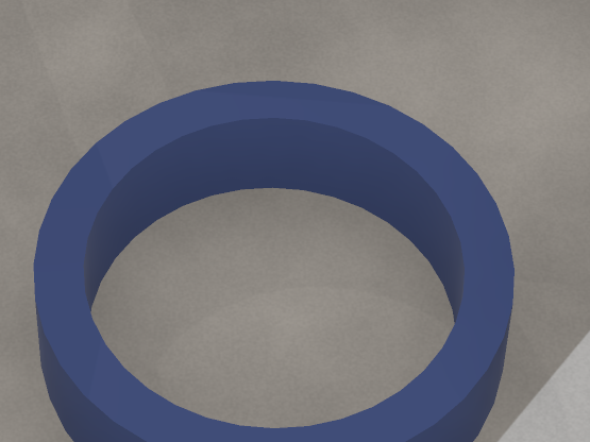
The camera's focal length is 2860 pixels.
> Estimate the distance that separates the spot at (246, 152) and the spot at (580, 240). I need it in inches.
2.9in.
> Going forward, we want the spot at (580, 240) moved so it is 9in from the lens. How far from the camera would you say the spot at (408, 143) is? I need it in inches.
23.2in.
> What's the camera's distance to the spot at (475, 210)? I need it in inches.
22.8in.
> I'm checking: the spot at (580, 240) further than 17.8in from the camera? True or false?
True.
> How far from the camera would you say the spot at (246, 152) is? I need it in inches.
23.7in.
